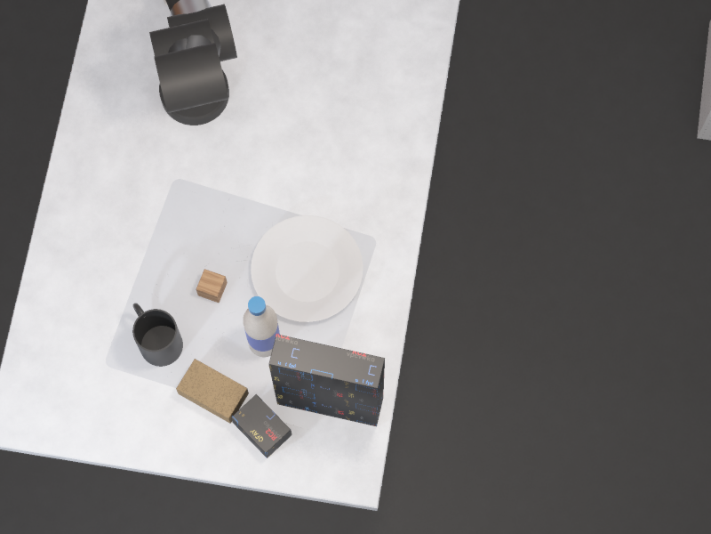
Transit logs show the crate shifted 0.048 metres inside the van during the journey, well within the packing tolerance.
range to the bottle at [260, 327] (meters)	2.86
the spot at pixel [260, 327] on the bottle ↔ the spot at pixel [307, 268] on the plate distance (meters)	0.24
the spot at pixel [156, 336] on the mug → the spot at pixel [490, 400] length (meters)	0.91
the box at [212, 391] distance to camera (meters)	2.95
